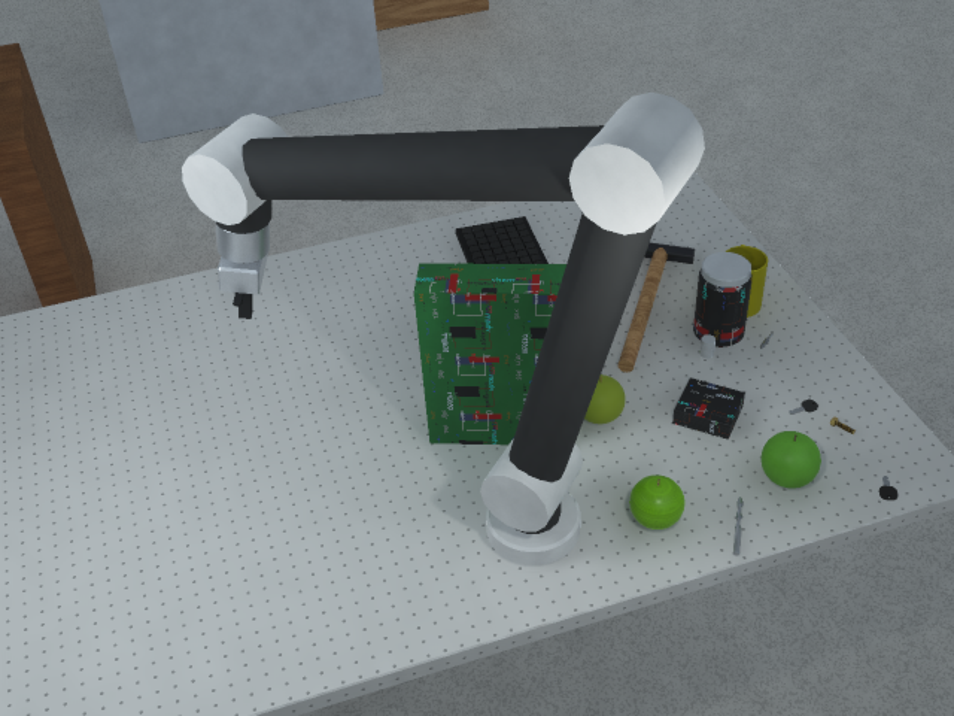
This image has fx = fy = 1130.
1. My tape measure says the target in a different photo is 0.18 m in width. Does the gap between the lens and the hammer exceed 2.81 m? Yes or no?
no
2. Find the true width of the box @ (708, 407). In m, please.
0.08
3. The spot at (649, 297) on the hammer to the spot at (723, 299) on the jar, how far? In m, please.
0.16
